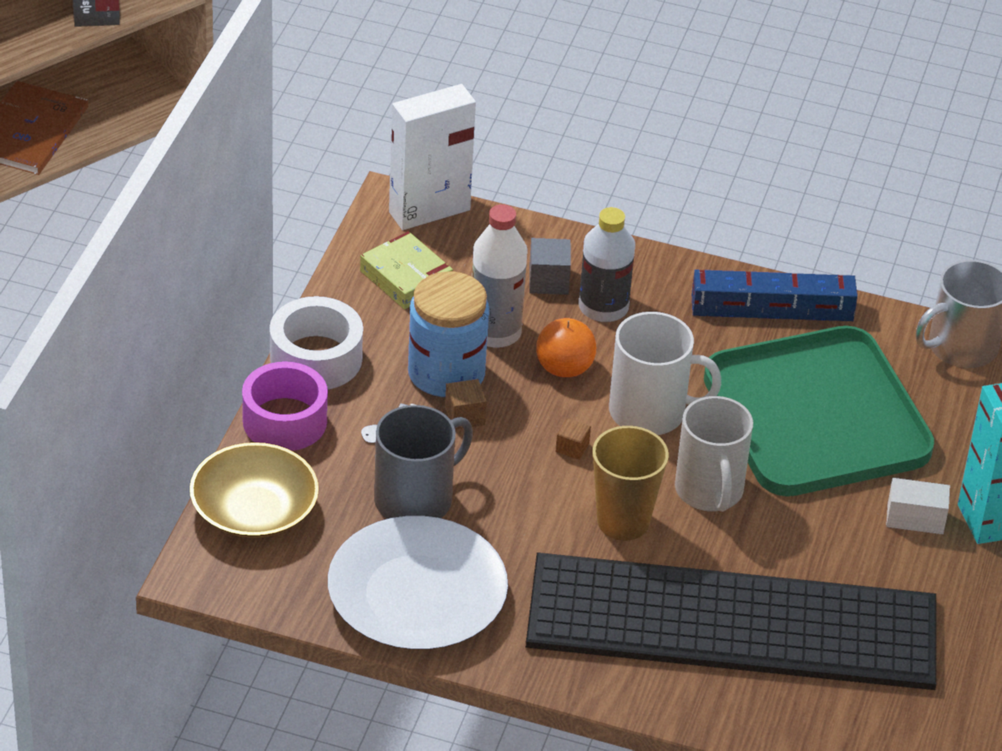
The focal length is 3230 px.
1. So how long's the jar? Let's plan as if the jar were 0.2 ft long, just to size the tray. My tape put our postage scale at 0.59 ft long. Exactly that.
0.4 ft.
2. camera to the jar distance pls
11.9 ft.
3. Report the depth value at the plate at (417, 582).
11.4 ft.
